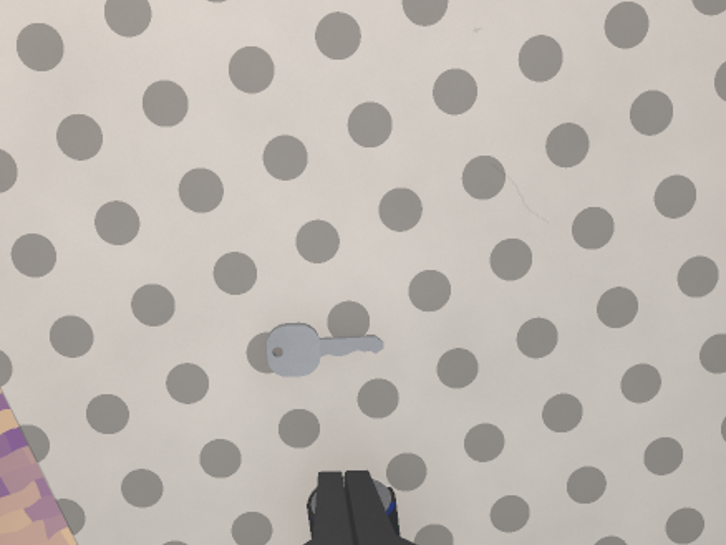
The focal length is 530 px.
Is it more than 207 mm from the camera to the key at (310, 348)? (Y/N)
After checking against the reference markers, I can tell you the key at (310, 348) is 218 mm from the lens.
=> Y
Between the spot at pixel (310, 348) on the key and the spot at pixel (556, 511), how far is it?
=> ~134 mm
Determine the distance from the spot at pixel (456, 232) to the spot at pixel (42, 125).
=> ~170 mm
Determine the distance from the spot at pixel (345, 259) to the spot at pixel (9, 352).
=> ~143 mm
